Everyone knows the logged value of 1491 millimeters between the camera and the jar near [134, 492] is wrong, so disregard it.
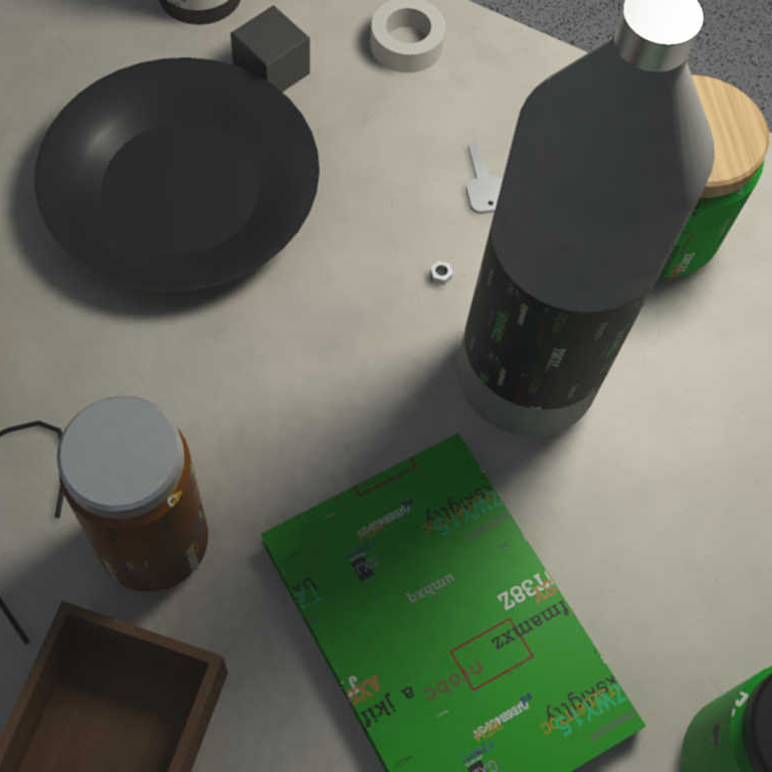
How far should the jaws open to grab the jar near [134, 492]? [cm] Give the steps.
Distance ≈ 56.8 cm
Edge pixels: (79, 522), (192, 465)
Size in pixels = √((192 − 79)² + (522 − 465)²) = 127 px
Focal length ≈ 1180 px
True size = distance × size in pixels ÷ focal length = 56.8 × 127 ÷ 1180 = 6.1 cm
